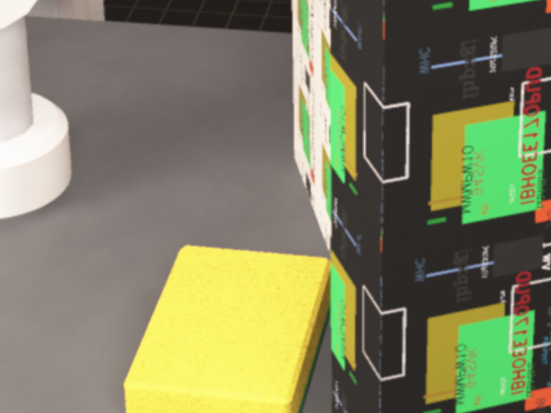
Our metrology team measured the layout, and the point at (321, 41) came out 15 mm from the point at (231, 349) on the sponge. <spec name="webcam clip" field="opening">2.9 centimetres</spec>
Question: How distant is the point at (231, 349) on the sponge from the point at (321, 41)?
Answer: It looks closer to 15.1 centimetres, so I'd double-check that 15 mm.

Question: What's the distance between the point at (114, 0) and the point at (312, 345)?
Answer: I get 194.9 centimetres.

